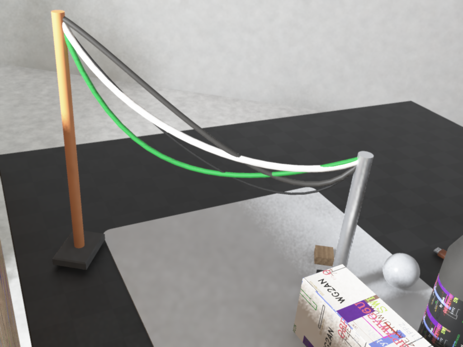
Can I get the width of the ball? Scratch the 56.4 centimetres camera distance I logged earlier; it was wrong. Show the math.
Depth ≈ 78.9 cm
Edge pixels: (383, 271), (419, 271)
Apparent size = 419 − 383 = 36 px
Focal length ≈ 500 px
Physical size = depth × apparent size / focal length = 78.9 × 36 / 500 = 5.7 cm
